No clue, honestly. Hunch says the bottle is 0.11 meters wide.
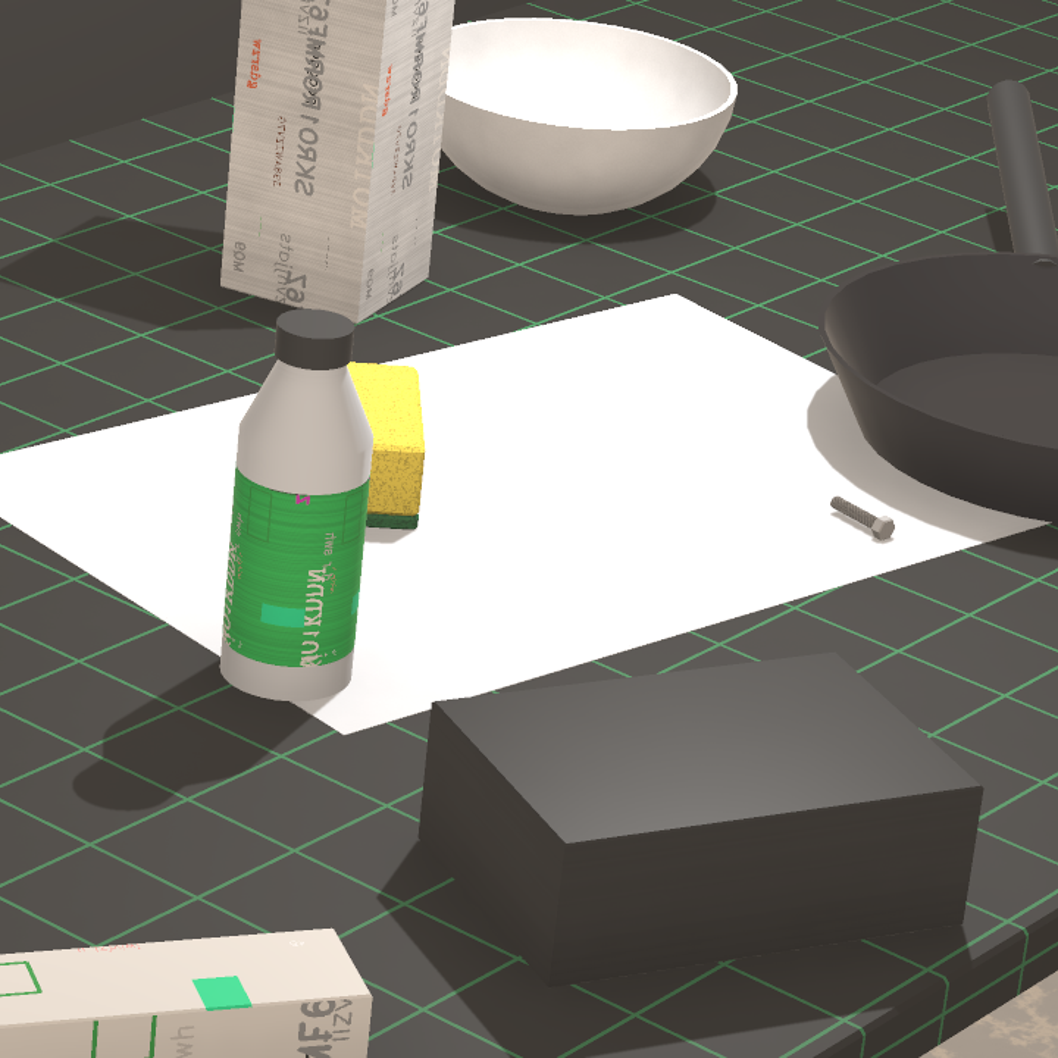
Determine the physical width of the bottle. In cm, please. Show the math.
Depth ≈ 185.8 cm
Edges: (234, 499), (366, 510)
Span in the image = √((366 − 234)² + (510 − 499)²) = 132 px
Focal length ≈ 4800 px
Physical span = depth × span in the image / focal length = 185.8 × 132 / 4800 = 5.1 cm
